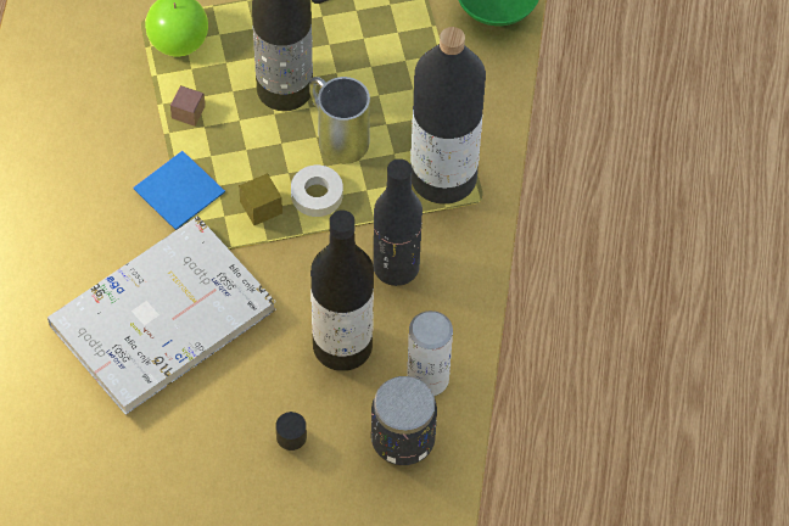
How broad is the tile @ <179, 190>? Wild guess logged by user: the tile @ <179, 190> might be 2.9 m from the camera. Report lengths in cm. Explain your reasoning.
Depth: about 326.4 cm
Edges: (157, 211), (200, 168)
Size in pixels = sqrt((200 - 157)^2 + (211 - 168)^2) = 61 px
Focal length: about 2500 px
Physical size = depth * size in pixels / focal length = 326.4 * 61 / 2500 = 8.0 cm
